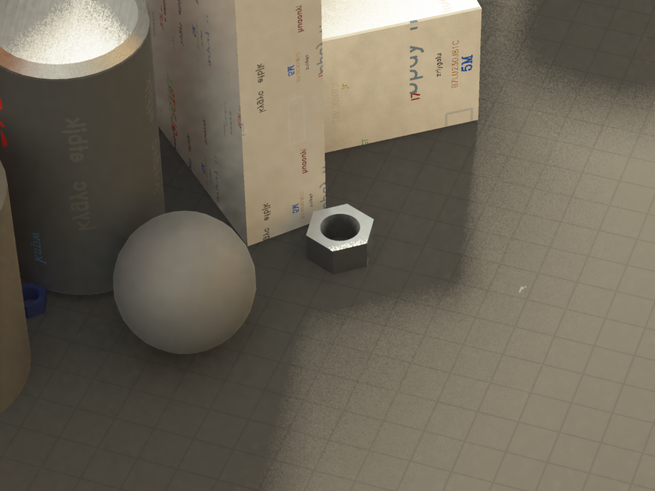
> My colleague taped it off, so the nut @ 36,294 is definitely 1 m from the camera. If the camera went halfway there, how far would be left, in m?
0.5
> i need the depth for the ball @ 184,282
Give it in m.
0.942
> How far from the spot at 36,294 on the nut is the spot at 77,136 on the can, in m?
0.086
